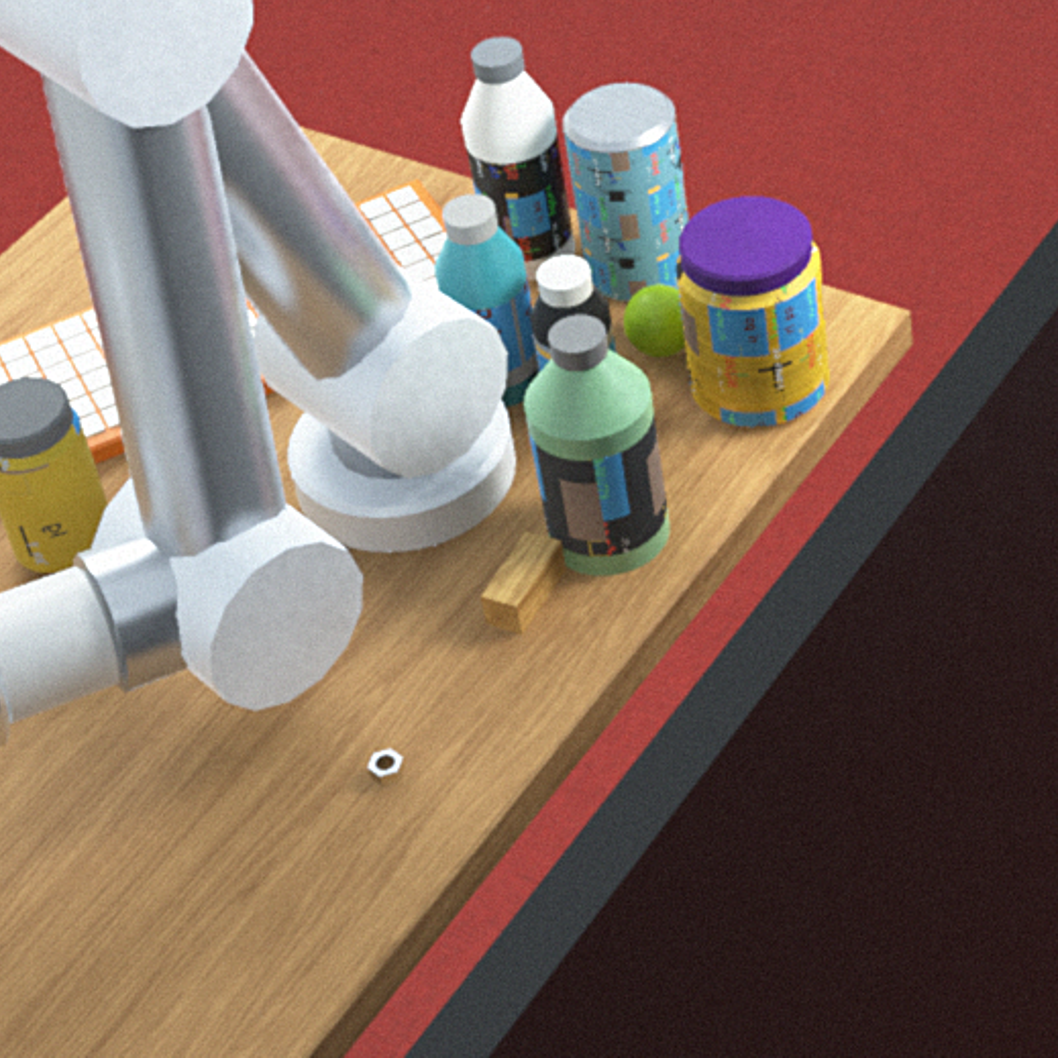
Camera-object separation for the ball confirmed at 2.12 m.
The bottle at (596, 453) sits 1.91 m from the camera.
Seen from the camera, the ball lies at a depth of 2.12 m.
